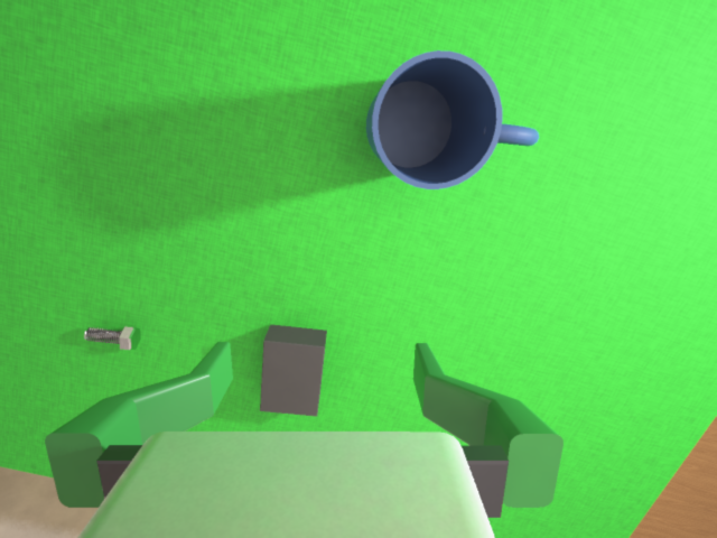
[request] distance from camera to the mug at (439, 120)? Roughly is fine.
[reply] 12 in.
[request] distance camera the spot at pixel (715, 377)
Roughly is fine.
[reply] 15 in.
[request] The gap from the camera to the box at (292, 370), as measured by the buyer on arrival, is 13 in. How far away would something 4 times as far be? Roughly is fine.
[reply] 52 in.
